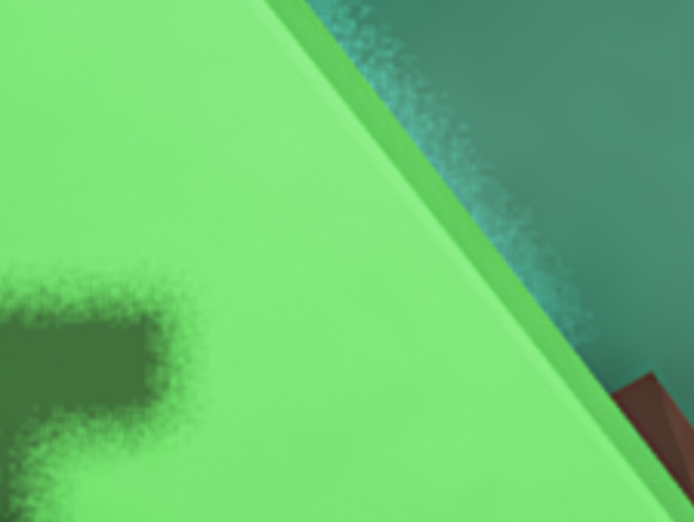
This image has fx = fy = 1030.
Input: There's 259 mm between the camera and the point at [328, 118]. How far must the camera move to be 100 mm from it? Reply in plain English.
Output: That comes to 159 mm.
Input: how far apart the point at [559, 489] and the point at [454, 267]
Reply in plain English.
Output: Straight line: 82 mm.
